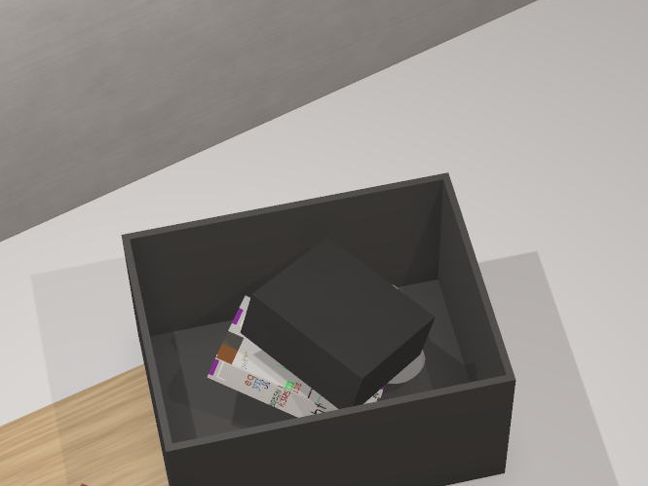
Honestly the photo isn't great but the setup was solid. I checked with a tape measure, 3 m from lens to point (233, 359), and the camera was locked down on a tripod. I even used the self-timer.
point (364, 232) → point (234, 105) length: 0.5 m.
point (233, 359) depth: 3 m.
